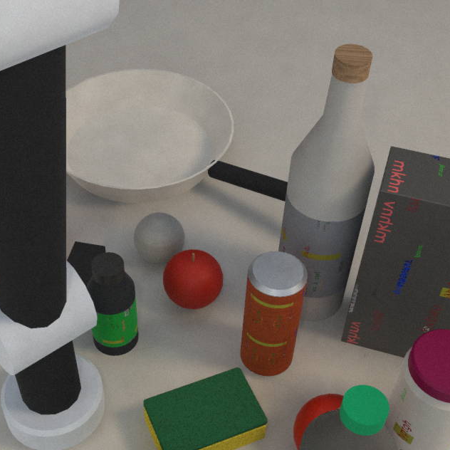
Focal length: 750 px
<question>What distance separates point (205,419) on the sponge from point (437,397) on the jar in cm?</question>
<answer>20.5</answer>
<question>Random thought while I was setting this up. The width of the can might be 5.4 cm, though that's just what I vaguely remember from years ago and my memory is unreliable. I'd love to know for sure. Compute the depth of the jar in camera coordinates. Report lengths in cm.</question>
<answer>59.9</answer>
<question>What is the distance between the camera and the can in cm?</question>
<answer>66.9</answer>
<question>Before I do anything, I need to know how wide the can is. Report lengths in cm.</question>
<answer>5.1</answer>
